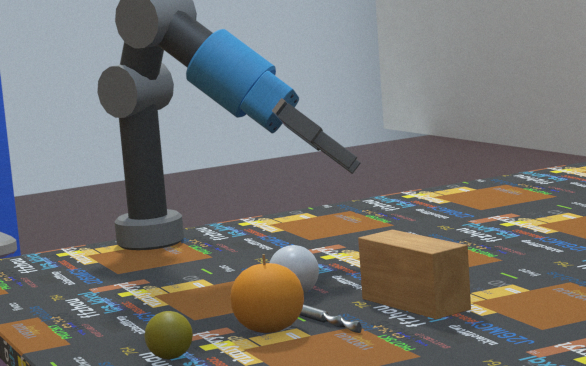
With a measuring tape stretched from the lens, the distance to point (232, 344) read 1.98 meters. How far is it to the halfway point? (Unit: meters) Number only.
0.99
